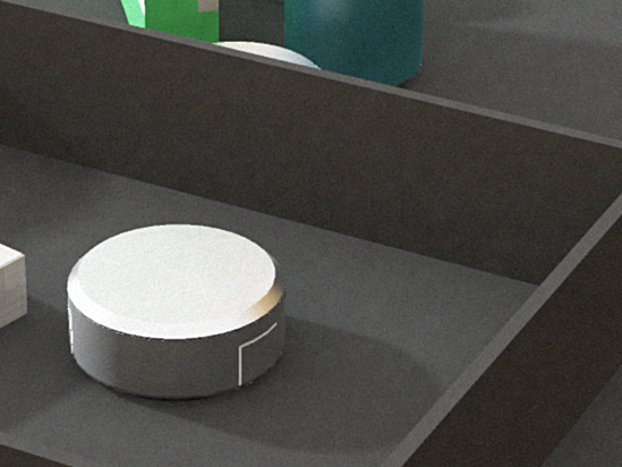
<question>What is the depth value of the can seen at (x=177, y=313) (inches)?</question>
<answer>41</answer>
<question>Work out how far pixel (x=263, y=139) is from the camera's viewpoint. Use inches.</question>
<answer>45</answer>
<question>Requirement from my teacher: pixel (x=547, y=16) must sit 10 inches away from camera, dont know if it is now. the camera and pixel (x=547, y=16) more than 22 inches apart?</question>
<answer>yes</answer>
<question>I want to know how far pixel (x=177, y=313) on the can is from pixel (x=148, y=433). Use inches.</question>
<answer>2</answer>
